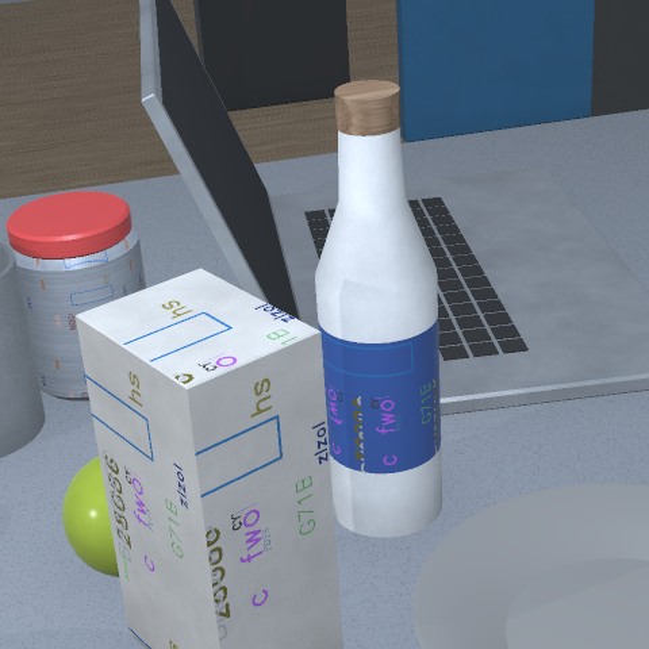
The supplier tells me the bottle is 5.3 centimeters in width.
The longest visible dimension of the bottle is 21.5 centimeters.
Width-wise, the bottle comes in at 5.3 centimeters.
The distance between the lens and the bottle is 56.5 centimeters.
